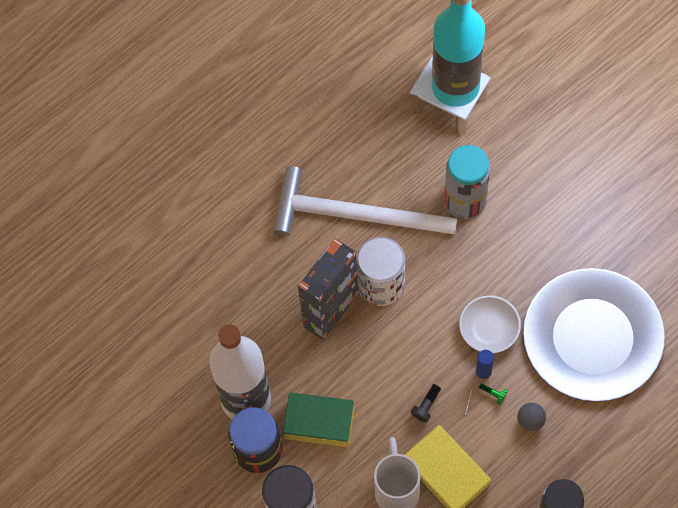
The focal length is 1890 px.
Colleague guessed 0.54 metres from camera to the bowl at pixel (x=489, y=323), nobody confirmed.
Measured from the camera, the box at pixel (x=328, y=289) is 2.73 metres away.
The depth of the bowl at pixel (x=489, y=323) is 2.88 metres.
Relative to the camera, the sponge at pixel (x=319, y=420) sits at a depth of 2.8 metres.
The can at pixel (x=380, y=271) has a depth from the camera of 2.81 metres.
